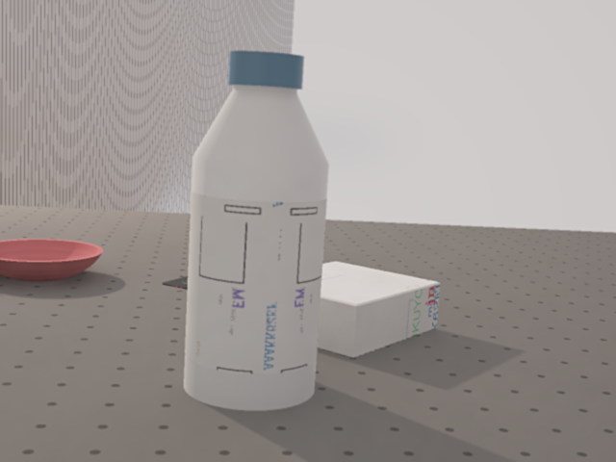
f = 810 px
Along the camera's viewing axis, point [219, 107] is 535.6 cm out.
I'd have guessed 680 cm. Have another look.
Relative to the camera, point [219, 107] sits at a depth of 535.6 cm.
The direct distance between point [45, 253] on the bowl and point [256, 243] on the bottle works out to 29.6 cm.
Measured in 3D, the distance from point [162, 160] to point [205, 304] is 479.5 cm.
